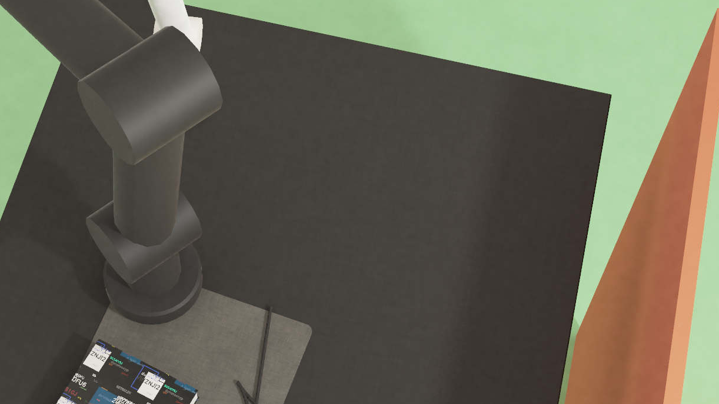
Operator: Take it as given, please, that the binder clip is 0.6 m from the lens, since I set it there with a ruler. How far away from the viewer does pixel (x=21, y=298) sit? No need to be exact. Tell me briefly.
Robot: Roughly 2 m from the viewpoint.
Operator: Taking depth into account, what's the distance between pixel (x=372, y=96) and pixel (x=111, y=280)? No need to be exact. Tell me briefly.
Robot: roughly 0.5 m
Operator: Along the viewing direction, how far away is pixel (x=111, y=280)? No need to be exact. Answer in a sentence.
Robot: It's roughly 2 m from the lens.
